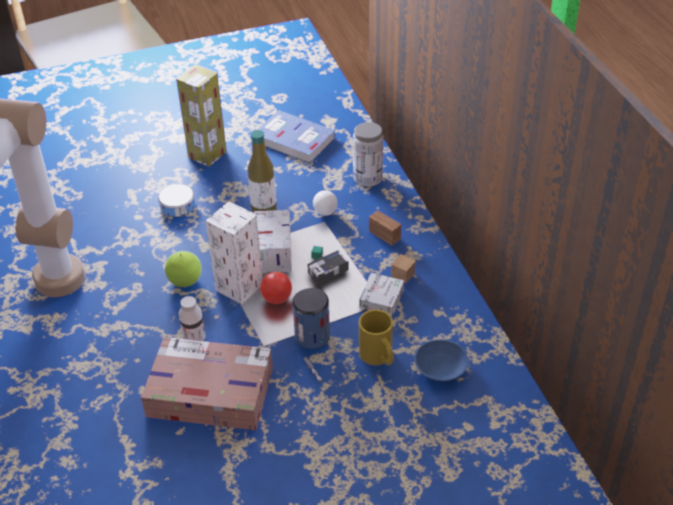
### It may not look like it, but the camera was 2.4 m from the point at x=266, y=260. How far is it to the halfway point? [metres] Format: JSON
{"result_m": 1.2}

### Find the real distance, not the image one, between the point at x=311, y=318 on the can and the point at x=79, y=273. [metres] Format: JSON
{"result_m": 0.61}

